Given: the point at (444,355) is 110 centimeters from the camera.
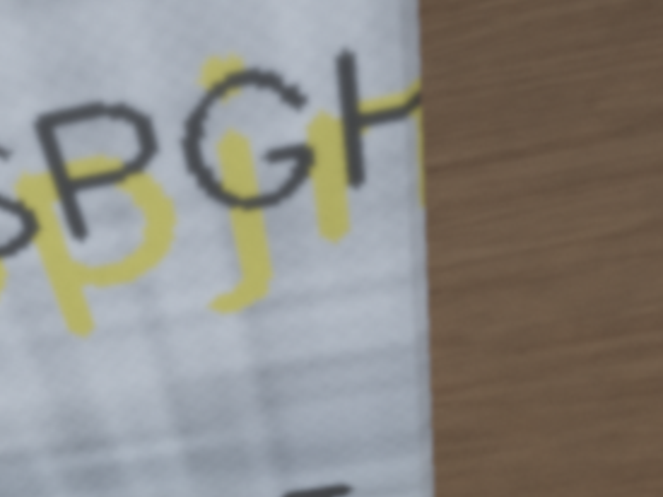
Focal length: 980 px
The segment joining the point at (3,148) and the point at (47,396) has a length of 3.4 centimeters.
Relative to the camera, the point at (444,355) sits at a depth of 110 centimeters.
